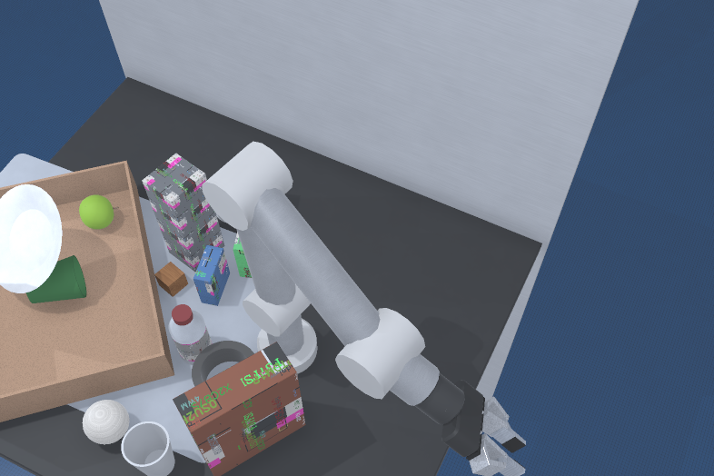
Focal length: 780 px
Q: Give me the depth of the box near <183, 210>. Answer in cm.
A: 122.4
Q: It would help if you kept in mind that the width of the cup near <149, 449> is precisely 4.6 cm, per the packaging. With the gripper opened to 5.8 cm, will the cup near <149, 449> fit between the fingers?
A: yes
